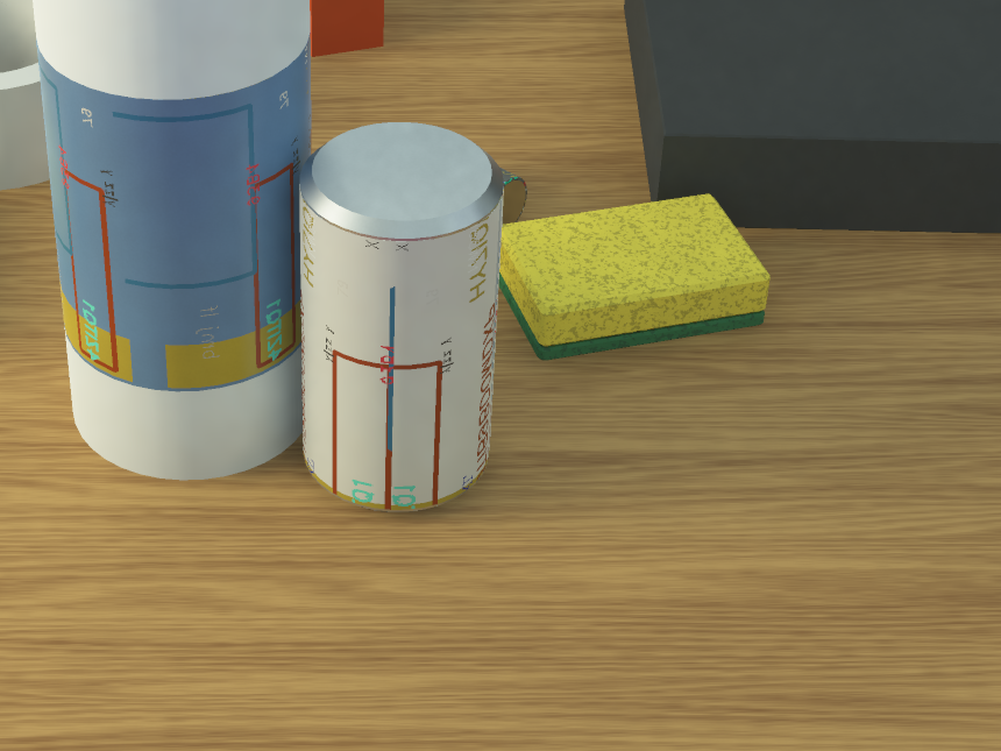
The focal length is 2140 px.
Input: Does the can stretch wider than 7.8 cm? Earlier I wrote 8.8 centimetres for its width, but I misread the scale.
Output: Nope.
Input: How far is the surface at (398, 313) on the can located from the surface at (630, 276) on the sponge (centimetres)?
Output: 15.7 cm.
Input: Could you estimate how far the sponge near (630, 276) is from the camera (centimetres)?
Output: 81.1 cm.
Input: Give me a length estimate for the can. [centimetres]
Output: 13.3 cm.
